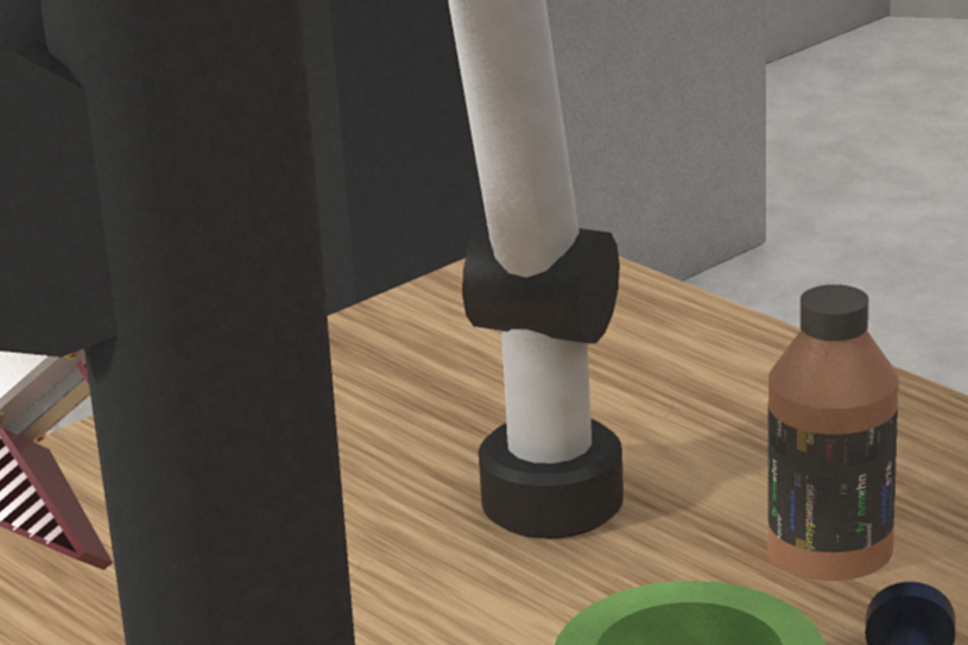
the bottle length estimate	134 millimeters
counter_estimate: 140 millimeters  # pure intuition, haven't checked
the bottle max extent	134 millimeters
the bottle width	56 millimeters
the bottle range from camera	1080 millimeters
